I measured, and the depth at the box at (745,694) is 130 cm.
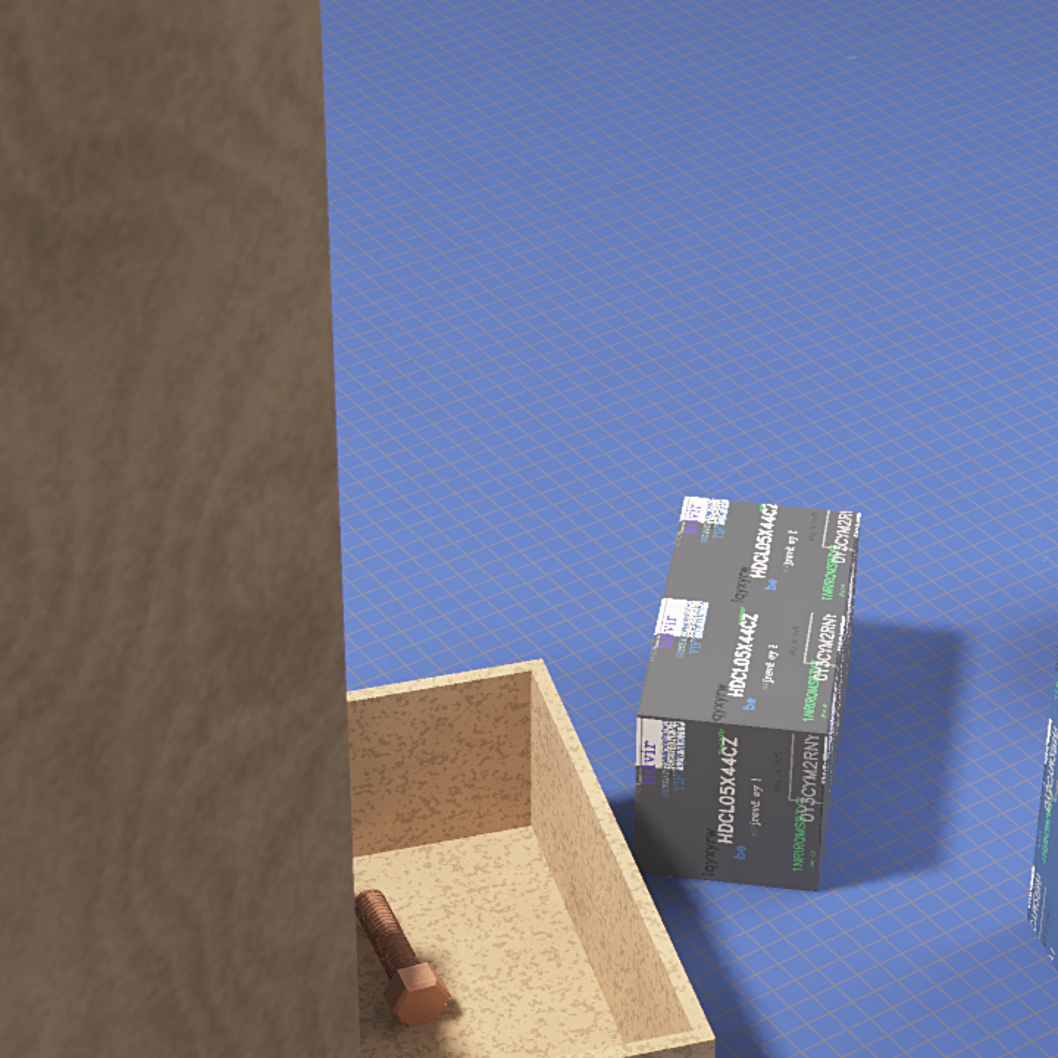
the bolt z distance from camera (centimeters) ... 126.8
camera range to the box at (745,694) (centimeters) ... 130
